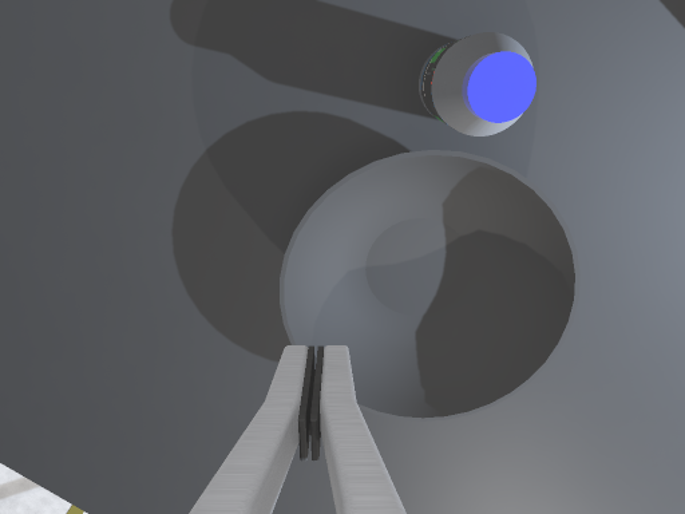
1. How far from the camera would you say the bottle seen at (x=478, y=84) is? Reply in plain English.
About 21.4 cm.
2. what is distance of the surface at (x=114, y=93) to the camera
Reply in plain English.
Close to 32.9 cm.
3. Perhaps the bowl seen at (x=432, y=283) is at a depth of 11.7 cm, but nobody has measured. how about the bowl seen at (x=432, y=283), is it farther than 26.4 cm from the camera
yes
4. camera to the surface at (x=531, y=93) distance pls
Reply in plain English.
The surface at (x=531, y=93) sits about 21.4 cm away.
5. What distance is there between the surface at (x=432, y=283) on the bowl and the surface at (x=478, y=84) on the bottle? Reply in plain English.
About 17.9 cm apart.
